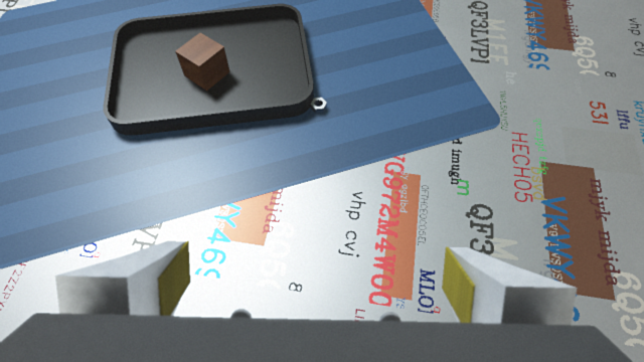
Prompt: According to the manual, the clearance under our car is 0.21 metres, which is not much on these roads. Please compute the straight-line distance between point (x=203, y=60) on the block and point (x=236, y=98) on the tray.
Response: 0.044 metres

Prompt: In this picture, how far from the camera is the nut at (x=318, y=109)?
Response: 0.423 metres

